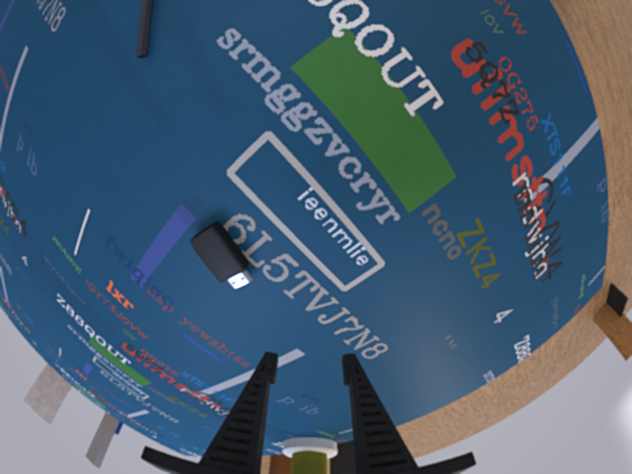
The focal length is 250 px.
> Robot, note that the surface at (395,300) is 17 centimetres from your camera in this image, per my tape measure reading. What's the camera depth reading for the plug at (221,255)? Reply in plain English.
The depth of the plug at (221,255) is 14 centimetres.
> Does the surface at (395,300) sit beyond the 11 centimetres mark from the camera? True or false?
True
